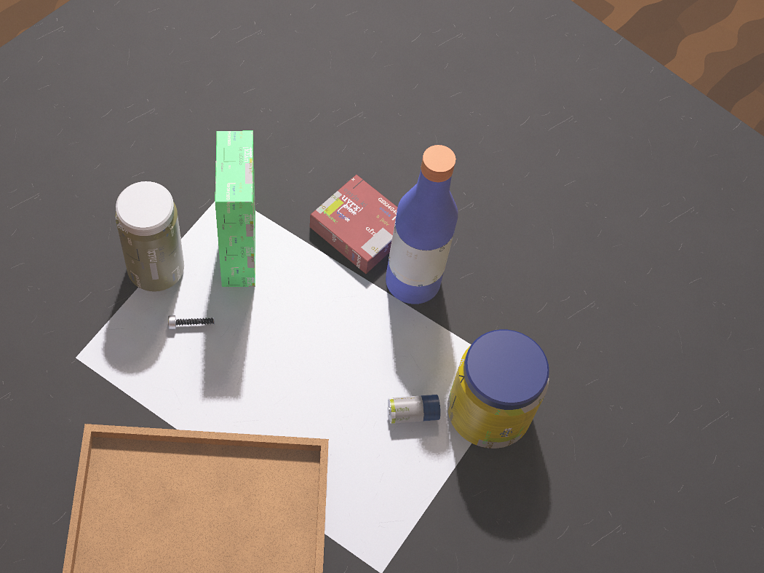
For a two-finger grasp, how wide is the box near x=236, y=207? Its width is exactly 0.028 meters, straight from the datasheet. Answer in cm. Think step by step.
Real size: about 2.8 cm (given)
Answer: 2.8 cm
